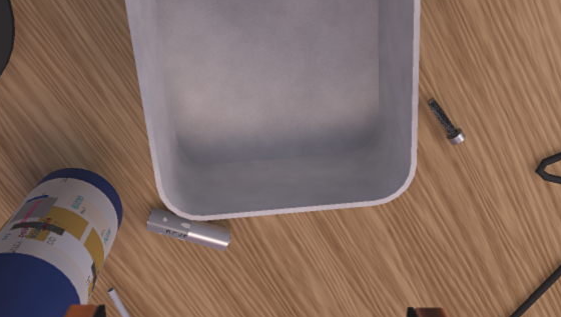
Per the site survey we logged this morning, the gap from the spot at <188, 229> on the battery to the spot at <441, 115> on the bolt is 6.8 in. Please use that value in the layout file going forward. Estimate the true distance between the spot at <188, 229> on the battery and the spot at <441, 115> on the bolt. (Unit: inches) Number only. 6.8
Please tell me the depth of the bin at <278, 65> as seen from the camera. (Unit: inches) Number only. 12.8
